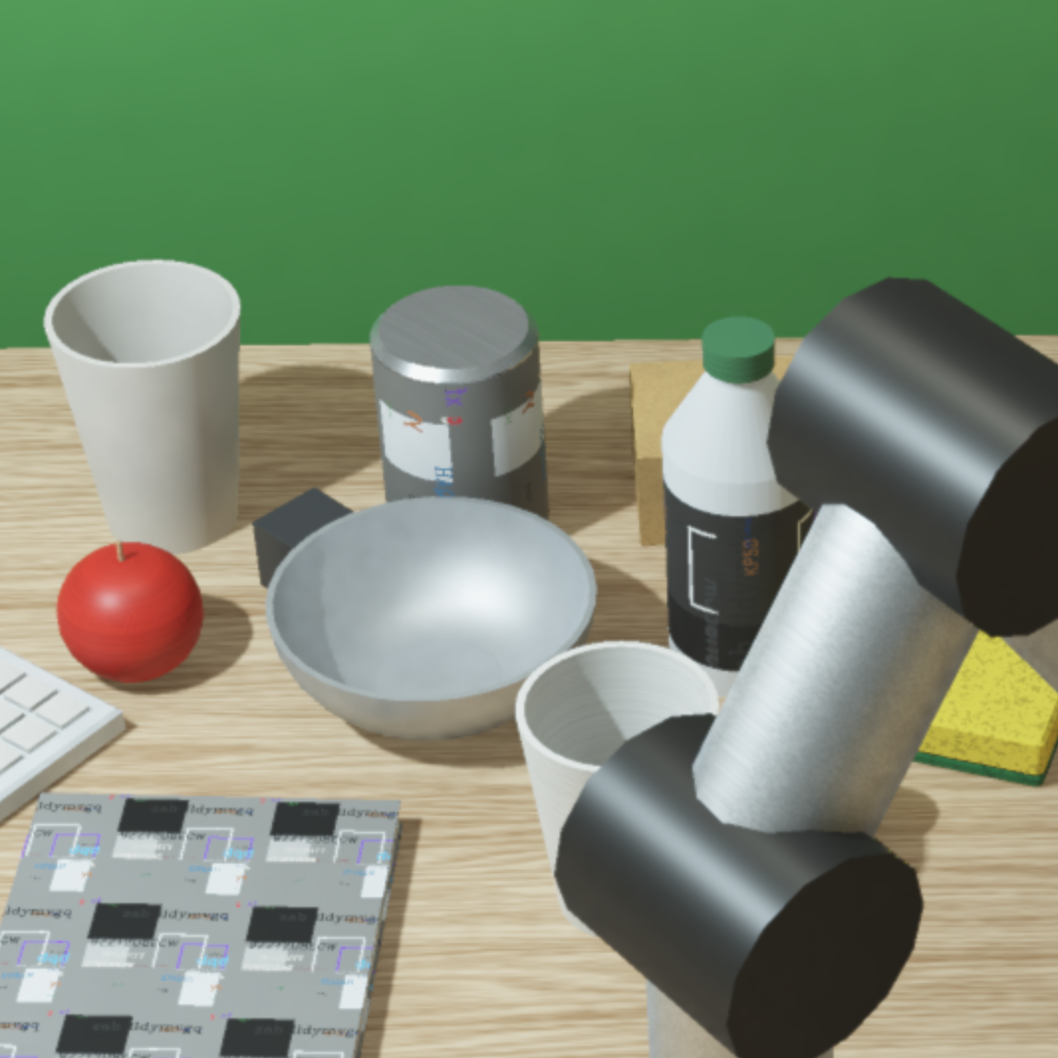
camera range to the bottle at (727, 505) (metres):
1.41
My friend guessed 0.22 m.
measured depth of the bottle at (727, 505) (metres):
1.41
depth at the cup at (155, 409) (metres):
1.48
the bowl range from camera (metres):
1.5
